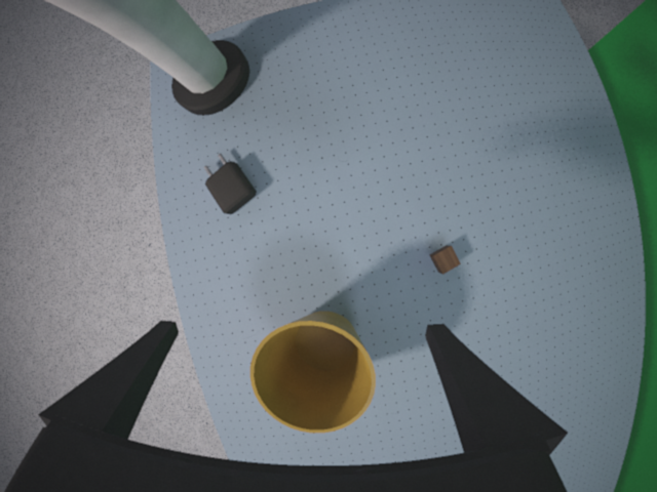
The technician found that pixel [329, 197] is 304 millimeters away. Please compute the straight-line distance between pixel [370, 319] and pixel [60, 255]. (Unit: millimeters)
1500 millimeters

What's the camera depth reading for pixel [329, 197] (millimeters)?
304 millimeters

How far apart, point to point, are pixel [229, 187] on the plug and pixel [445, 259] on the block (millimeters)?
213 millimeters

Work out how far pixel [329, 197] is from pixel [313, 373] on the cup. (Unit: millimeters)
174 millimeters

